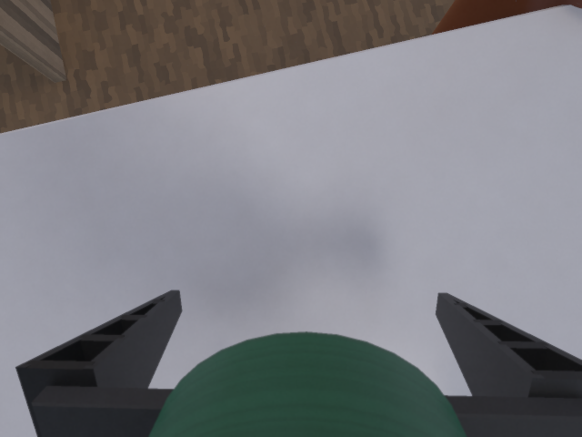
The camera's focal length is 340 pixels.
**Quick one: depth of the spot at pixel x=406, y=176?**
18.3 cm.

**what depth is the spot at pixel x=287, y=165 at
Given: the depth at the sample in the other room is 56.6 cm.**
It's roughly 18.2 cm from the lens.

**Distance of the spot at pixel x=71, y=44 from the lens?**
Roughly 110.9 cm from the viewpoint.

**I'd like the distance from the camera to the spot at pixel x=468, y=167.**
Close to 18.4 cm.

